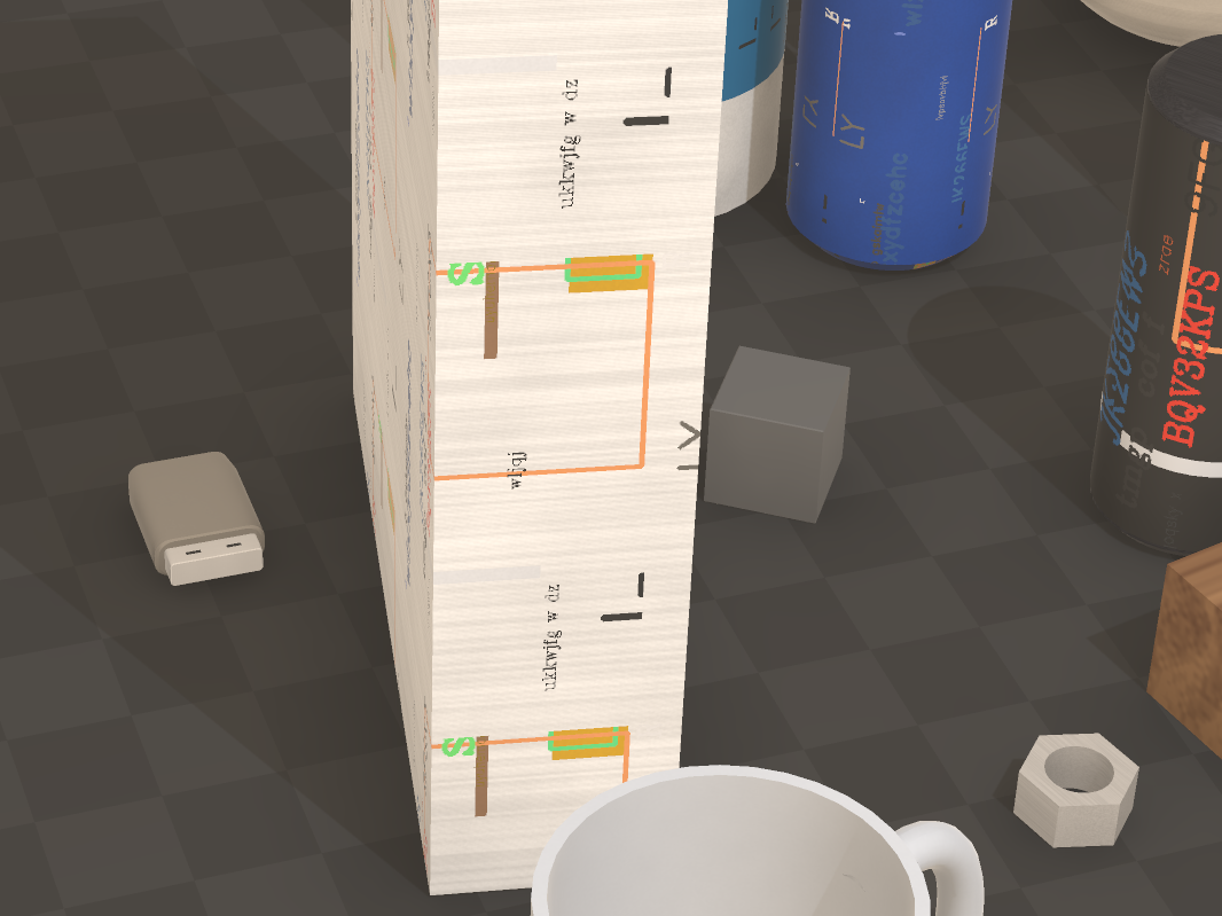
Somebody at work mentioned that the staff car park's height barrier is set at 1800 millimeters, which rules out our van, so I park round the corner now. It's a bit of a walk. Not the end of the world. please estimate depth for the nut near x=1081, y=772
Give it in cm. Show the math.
Actual size ≈ 2.8 cm
Opposite edges: (1018, 782), (1133, 798)
Size in the image = √((1133 − 1018)² + (798 − 782)²) = 116 px
Focal length ≈ 3670 px
Distance = focal length × actual size ÷ size in the image = 3670 × 2.8 ÷ 116 = 88.6 cm
